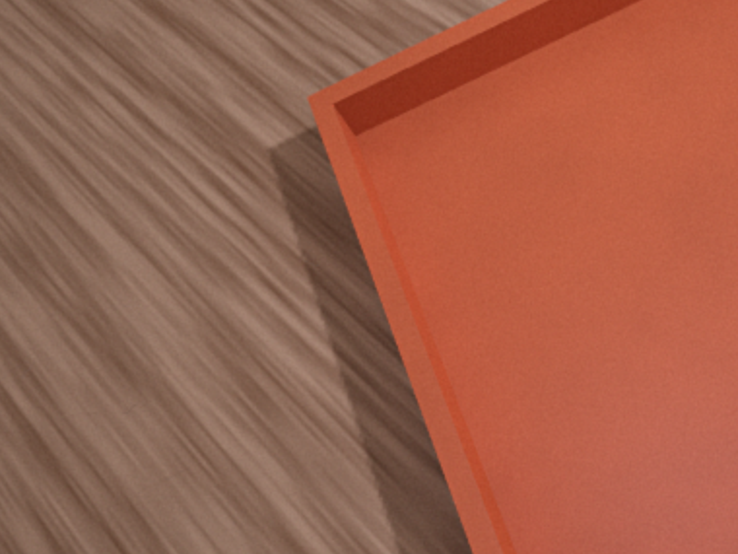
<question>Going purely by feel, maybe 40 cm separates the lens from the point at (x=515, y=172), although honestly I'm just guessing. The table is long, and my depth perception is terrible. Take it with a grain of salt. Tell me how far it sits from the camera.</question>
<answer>29.5 cm</answer>
